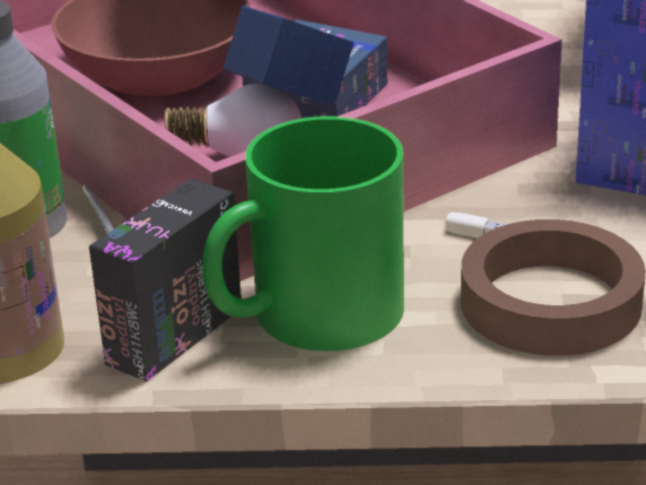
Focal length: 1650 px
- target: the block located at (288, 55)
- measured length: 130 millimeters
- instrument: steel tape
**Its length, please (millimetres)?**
130 millimeters

